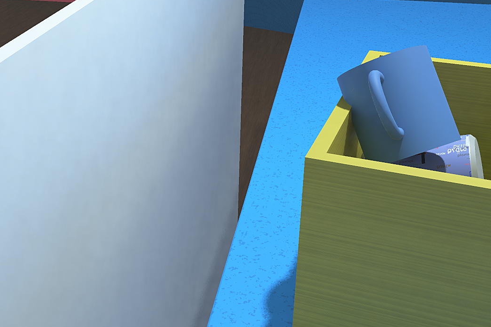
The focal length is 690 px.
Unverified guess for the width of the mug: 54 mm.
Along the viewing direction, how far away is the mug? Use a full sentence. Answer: The depth of the mug is 596 mm.
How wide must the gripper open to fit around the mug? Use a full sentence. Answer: The mug measures 83 mm across.
